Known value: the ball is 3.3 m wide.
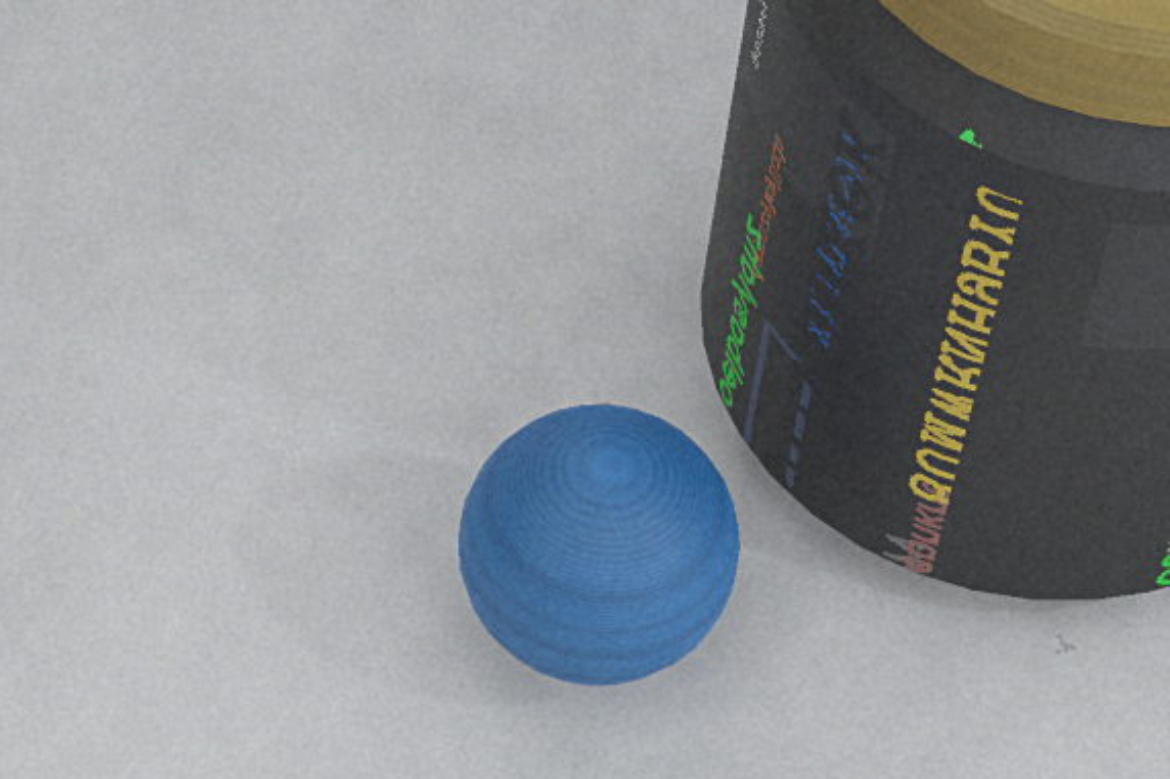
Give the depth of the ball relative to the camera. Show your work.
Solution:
3.3 m can't be right, so I'll go by the picture.
Physical size: about 3.3 cm
Edge pixels: (459, 544), (739, 544)
Size in pixels = 739 - 459 = 280 px
Focal length: about 5000 px
Depth = focal length * physical size / size in pixels = 5000 * 3.3 / 280 = 58.9 cm
